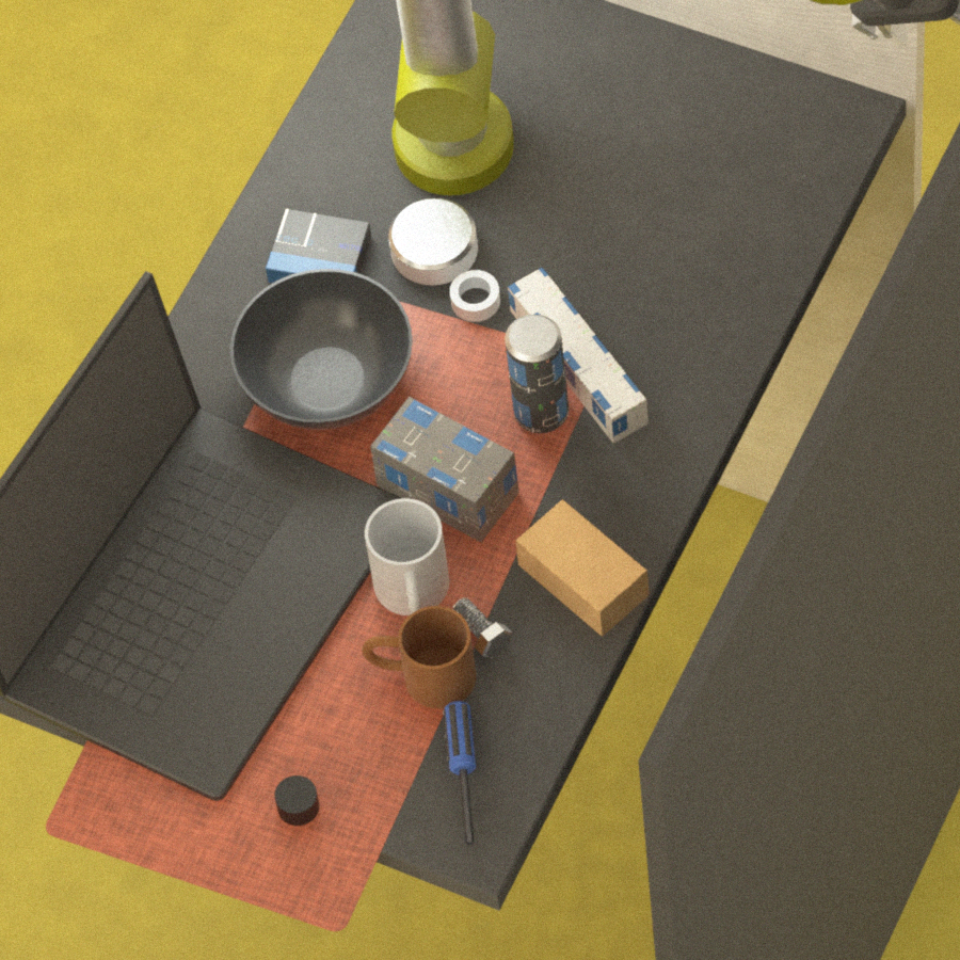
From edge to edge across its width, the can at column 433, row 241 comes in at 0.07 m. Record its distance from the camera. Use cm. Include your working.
Actual size = 7.0 cm (as stated)
Endpoints: (389, 242), (476, 242)
Size in pixels = 476 - 389 = 87 px
Focal length ≈ 4560 px
Distance = focal length * actual size / size in pixels = 4560 * 7.0 / 87 = 366.9 cm
